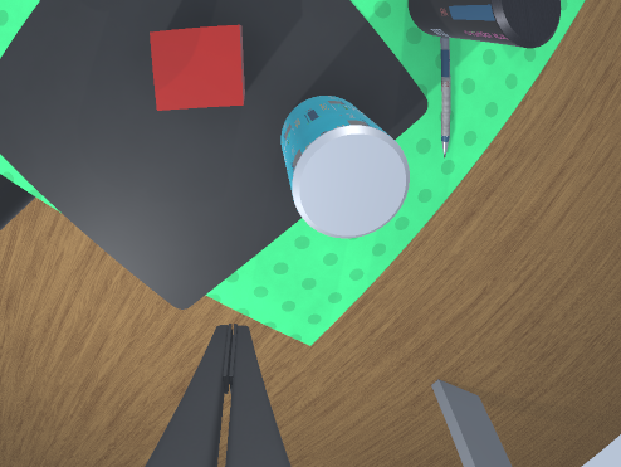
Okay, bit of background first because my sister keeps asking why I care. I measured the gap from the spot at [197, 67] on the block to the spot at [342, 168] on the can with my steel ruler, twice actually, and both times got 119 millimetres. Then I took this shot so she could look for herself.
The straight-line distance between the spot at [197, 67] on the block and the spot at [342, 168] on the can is 119 millimetres.
